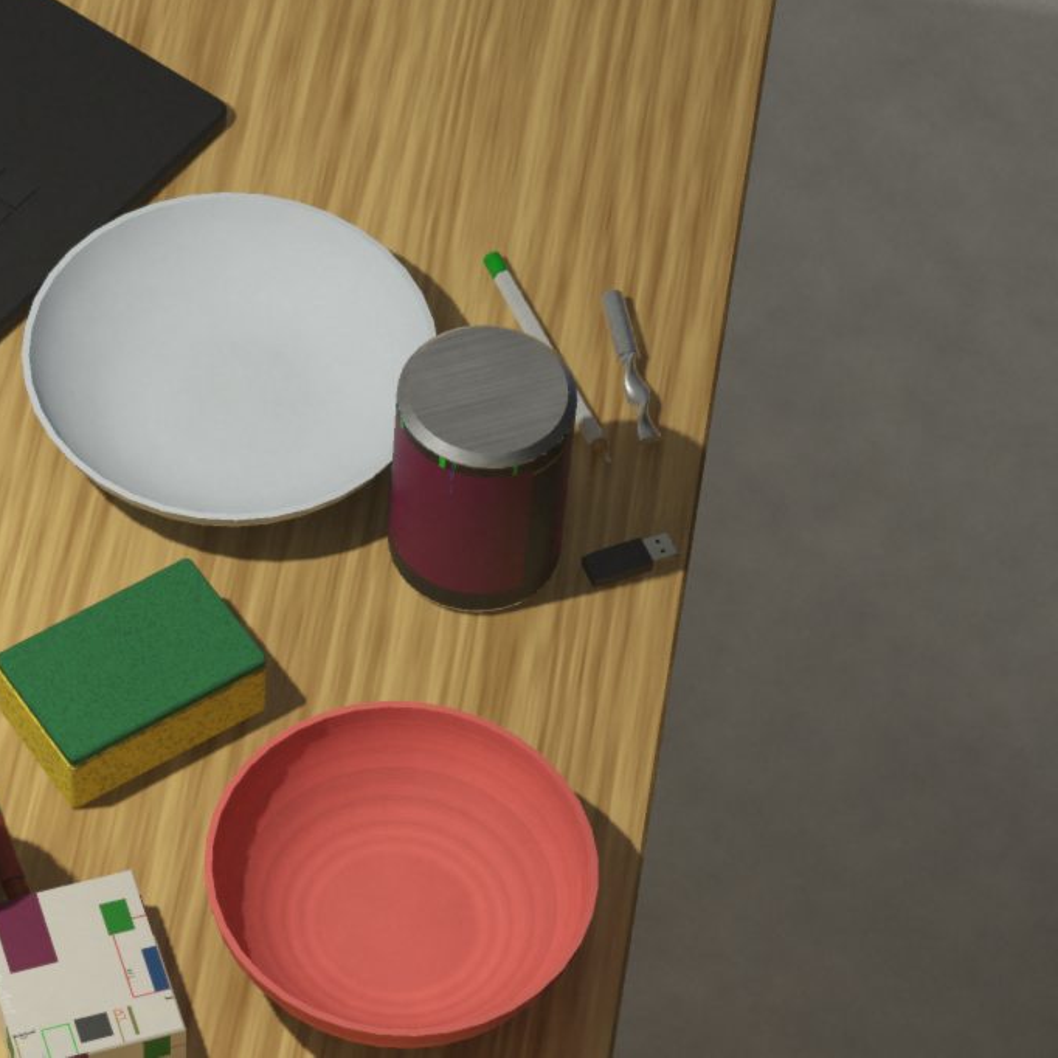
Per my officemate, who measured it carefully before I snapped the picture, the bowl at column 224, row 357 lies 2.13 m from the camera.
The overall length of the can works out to 0.13 m.
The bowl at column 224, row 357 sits 2.13 m from the camera.
